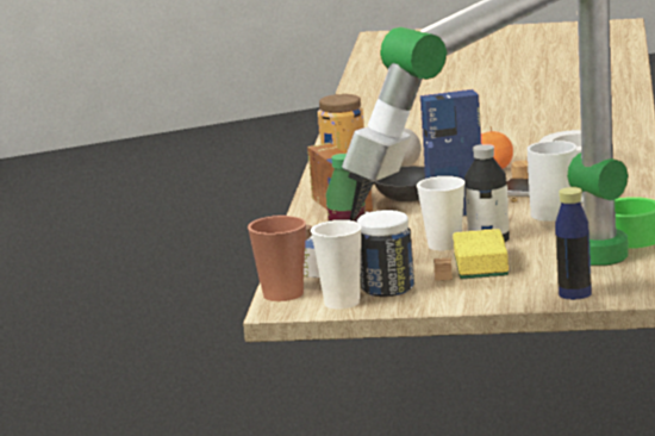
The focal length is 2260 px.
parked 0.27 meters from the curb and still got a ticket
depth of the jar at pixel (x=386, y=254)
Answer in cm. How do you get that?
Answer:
Real size ≈ 11.8 cm
Endpoints: (384, 211), (387, 295)
Size in the image = √((387 − 384)² + (295 − 211)²) = 84 px
Depth = focal length × real size / size in the image = 2260 × 11.8 / 84 = 317.5 cm
